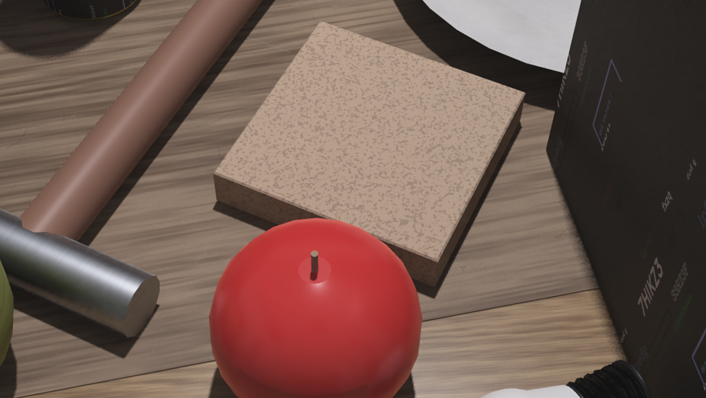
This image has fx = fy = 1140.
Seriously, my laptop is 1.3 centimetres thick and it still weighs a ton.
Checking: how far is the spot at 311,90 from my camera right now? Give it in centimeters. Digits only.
52.1
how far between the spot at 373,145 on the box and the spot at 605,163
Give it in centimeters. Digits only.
10.3
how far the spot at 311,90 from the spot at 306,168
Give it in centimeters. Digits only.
4.5
